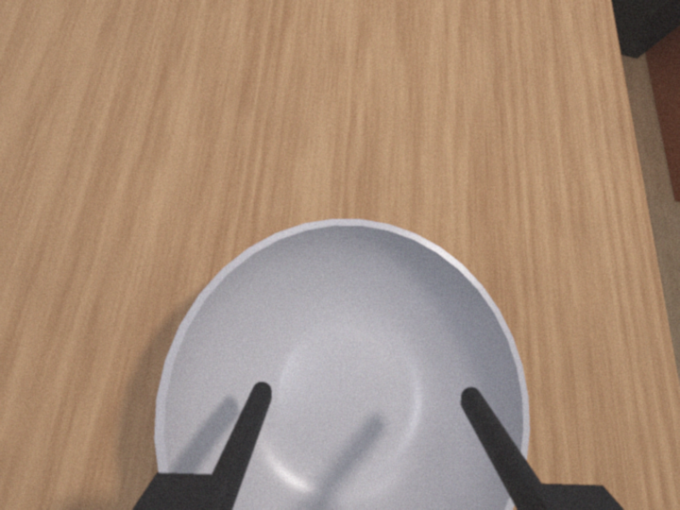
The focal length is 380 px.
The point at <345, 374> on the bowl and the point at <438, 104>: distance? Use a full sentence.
The Euclidean distance from the point at <345, 374> on the bowl to the point at <438, 104> measures 17.9 cm.

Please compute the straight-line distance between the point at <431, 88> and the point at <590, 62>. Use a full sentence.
The point at <431, 88> and the point at <590, 62> are 14.4 cm apart.

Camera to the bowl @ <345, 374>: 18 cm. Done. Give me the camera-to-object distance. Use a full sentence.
Seen from the camera, the bowl @ <345, 374> lies at a depth of 18 cm.

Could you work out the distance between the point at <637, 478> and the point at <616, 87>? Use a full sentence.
The direct distance between the point at <637, 478> and the point at <616, 87> works out to 26.4 cm.

